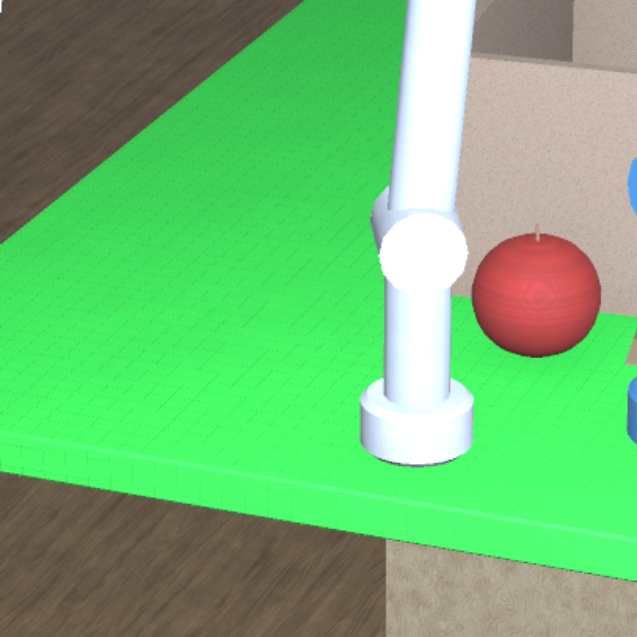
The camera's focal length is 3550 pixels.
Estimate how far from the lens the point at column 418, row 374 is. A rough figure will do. ~2.1 m.
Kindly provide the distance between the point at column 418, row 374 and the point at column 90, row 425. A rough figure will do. ~0.2 m.
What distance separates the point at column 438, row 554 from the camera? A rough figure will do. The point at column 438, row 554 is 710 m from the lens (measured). Roughly 3.4 m. The 710 m figure must have the wrong number or unit.
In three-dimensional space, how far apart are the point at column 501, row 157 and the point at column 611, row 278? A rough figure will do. ~0.1 m.
